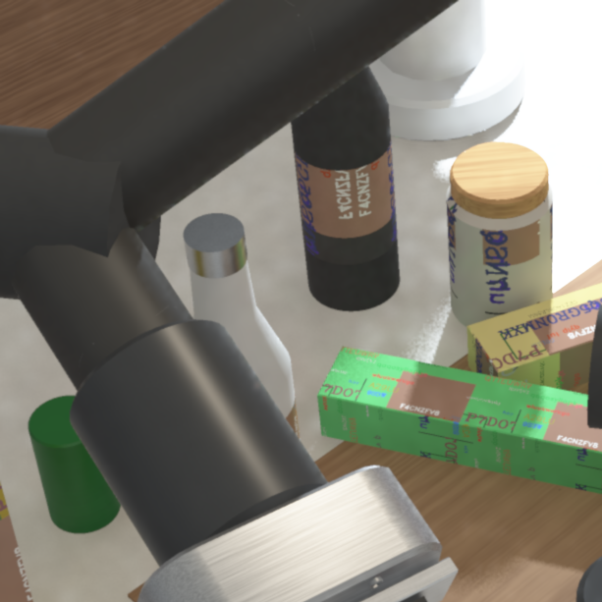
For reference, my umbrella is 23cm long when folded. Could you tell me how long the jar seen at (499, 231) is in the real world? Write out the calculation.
Distance ≈ 124.6 cm
Opposite edges: (497, 141), (504, 313)
Size in pixels = √((504 − 497)² + (313 − 141)²) = 172 px
Focal length ≈ 2030 px
Physical size = distance × size in pixels ÷ focal length = 124.6 × 172 ÷ 2030 = 10.6 cm
